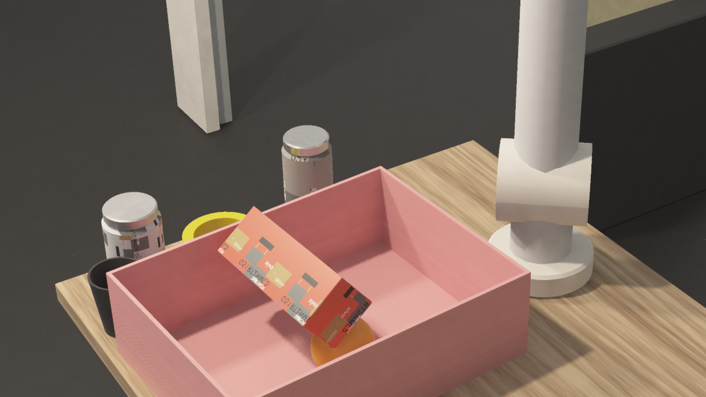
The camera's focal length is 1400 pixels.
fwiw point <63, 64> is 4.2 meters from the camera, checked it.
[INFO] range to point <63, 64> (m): 4.2
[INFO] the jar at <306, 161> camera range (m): 2.05
